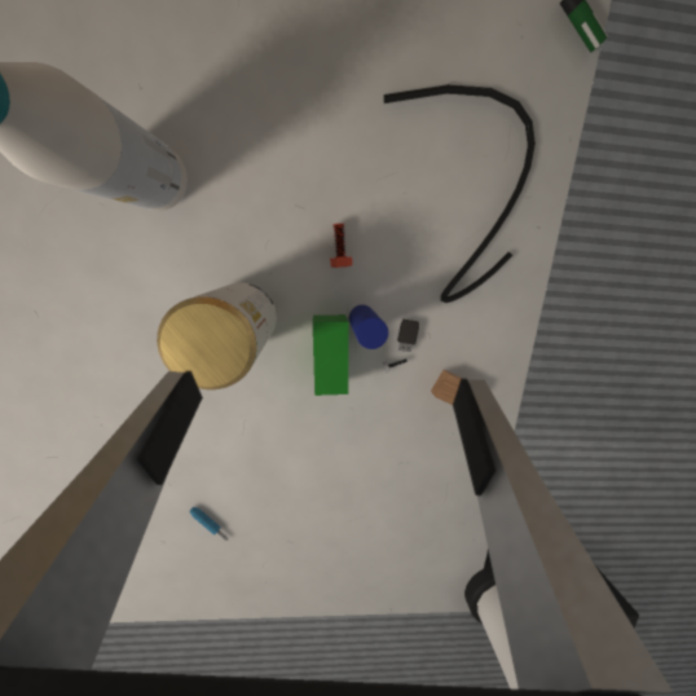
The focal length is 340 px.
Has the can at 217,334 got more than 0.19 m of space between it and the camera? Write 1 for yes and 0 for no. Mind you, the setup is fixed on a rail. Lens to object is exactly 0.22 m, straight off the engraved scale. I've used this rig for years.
1
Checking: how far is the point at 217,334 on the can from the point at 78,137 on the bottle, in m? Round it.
0.12 m
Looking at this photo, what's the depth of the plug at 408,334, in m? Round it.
0.34 m
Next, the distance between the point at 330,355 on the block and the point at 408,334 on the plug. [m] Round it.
0.09 m
